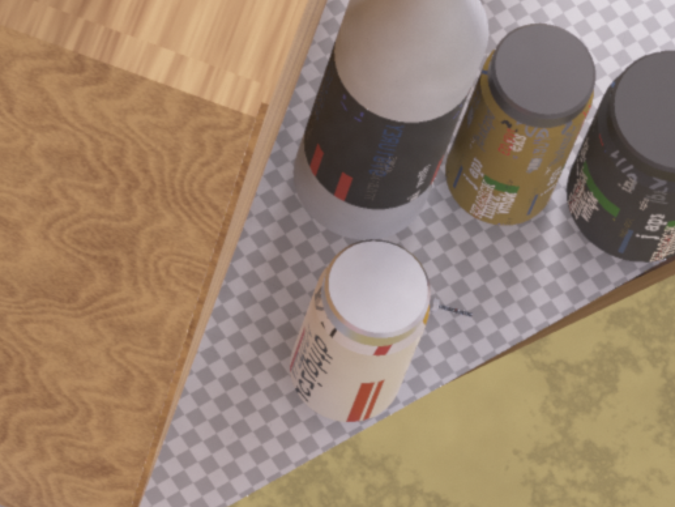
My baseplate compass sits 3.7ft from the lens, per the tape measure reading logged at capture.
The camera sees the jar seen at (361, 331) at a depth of 9.8ft.
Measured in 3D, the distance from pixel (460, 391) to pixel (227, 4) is 5.2ft.
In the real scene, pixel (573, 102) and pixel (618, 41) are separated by 0.6ft, point to point.
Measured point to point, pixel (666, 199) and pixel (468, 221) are 0.4ft apart.
